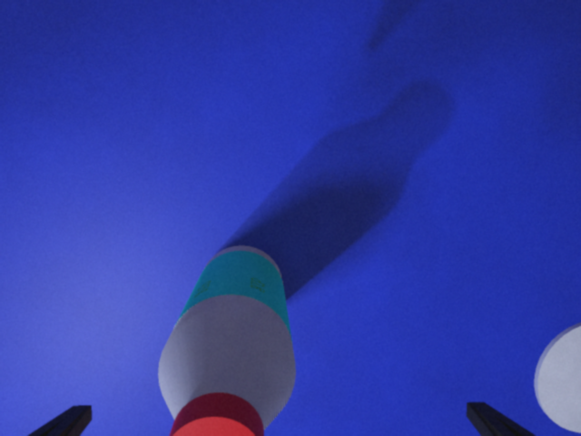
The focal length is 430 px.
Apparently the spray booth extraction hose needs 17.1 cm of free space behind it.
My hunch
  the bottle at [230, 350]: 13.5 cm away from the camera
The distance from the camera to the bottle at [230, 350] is 15.7 cm.
